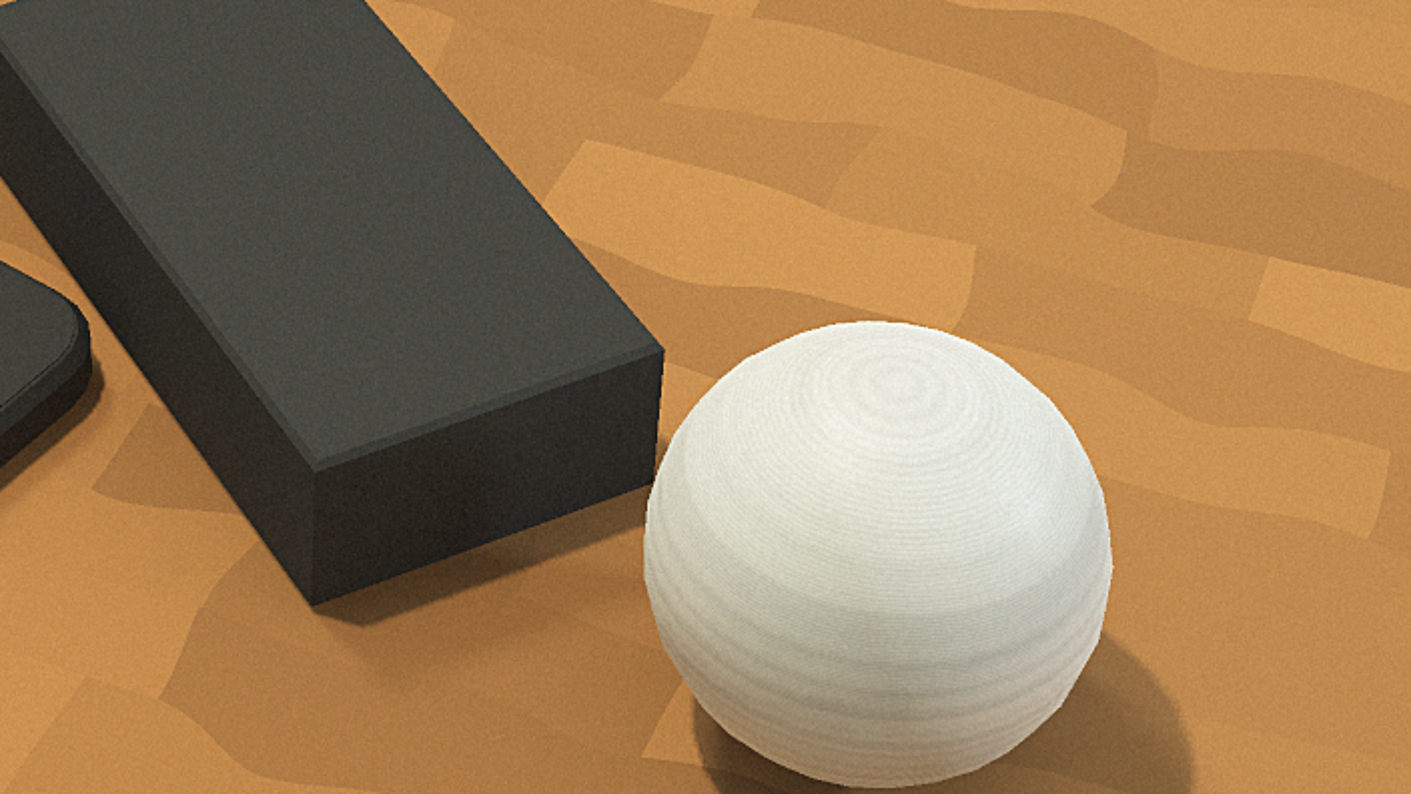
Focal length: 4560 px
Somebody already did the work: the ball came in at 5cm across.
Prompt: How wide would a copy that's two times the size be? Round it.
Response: Going by the figure you gave, it's 10cm.

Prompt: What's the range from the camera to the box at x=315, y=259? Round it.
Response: The camera is 55cm from the box at x=315, y=259.

